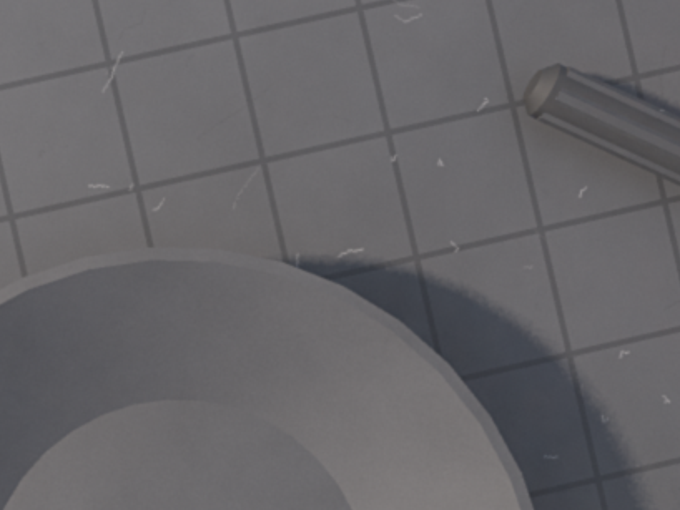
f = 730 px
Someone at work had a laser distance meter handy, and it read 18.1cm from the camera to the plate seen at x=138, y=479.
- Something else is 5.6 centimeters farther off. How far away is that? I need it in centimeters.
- 23.7 centimeters
